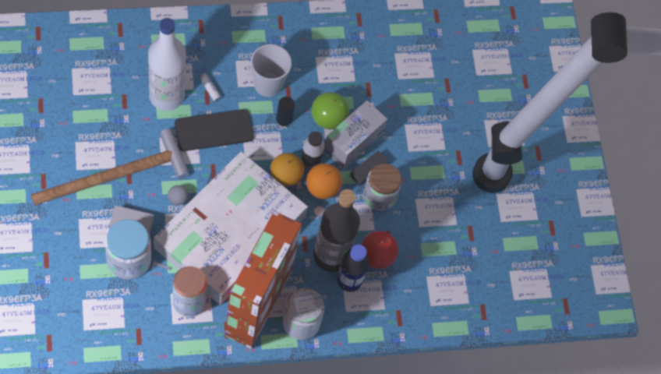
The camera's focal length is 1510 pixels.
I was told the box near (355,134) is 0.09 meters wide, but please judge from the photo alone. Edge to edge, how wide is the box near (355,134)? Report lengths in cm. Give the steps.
Depth ≈ 319.8 cm
Endpoints: (343, 121), (367, 147)
Size in the image = √((367 - 343)² + (147 - 121)²) = 35 px
True size = depth · size in the image / focal length = 319.8 · 35 / 1510 = 7.4 cm
